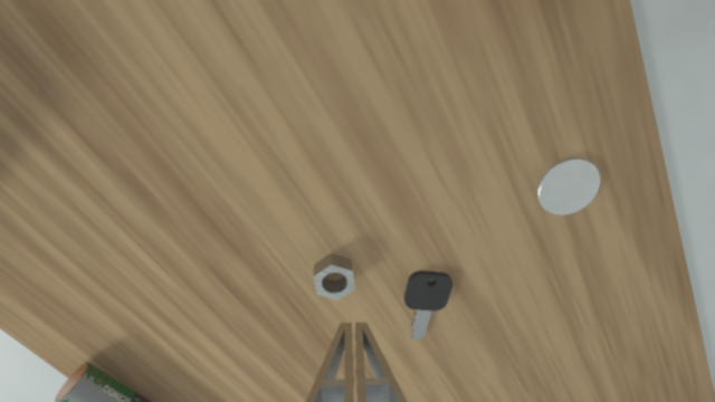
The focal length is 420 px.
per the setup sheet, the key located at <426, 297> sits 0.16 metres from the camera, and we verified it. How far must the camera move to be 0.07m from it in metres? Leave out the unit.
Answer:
0.09
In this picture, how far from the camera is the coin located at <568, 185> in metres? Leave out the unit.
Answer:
0.143
